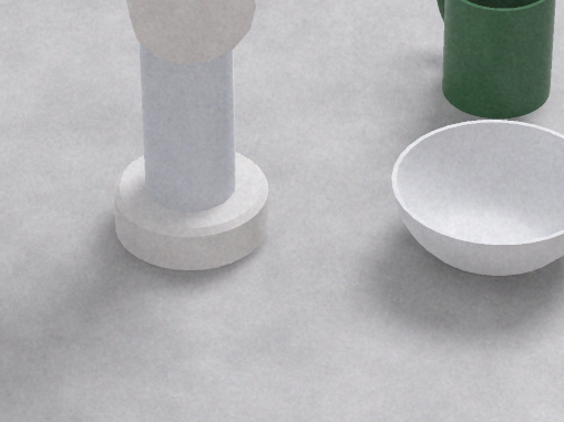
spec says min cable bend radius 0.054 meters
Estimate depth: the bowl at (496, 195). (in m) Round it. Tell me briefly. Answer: Somewhere near 1.9 meters.
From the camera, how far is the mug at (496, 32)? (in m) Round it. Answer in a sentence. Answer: The depth is 1.9 meters.
